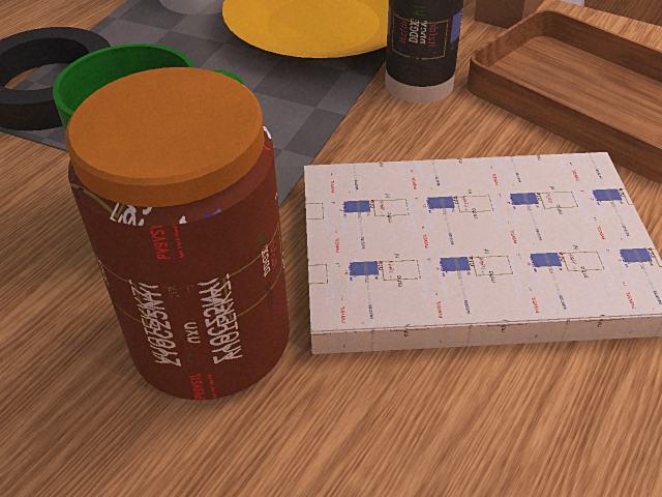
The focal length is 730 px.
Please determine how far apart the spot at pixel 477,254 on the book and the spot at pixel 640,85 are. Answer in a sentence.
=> A string stretched from the spot at pixel 477,254 on the book to the spot at pixel 640,85 would measure 25.4cm.
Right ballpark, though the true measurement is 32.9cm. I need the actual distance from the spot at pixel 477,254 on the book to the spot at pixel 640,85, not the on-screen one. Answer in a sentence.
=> The distance from the spot at pixel 477,254 on the book to the spot at pixel 640,85 is 32.9cm.
